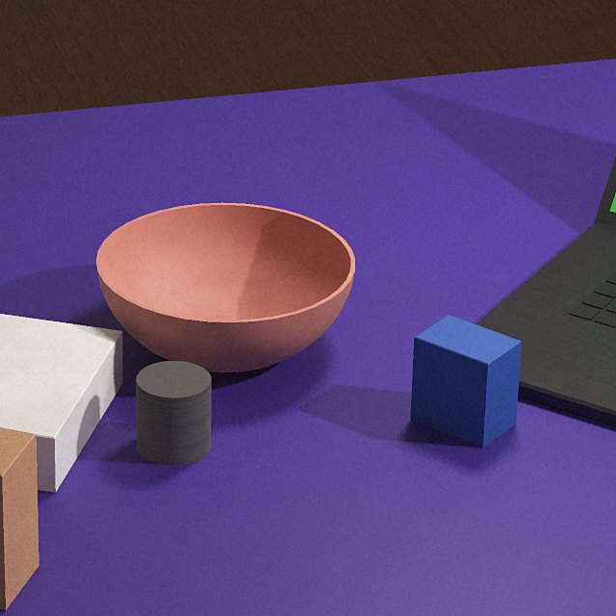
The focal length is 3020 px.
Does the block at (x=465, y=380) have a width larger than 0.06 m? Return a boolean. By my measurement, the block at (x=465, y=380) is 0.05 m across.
false
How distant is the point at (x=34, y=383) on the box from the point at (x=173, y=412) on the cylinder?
It comes to 0.07 m.
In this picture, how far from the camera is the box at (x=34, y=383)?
That's 1.4 m.
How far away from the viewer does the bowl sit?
The camera is 1.53 m from the bowl.
